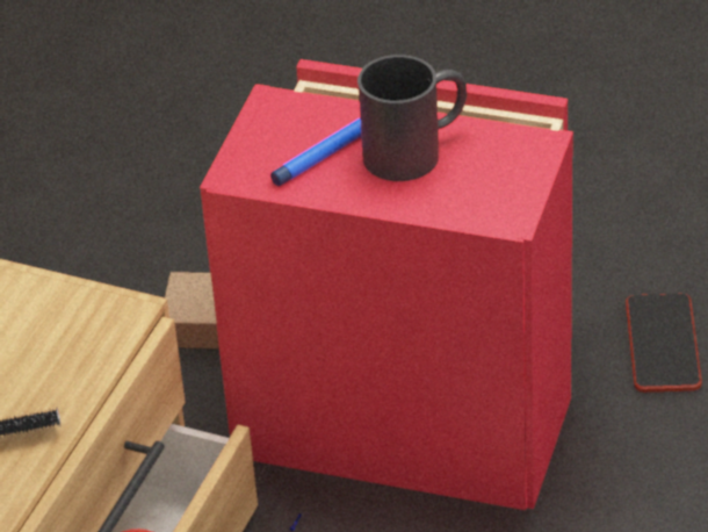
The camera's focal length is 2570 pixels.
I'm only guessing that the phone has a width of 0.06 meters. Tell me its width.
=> 0.07 meters
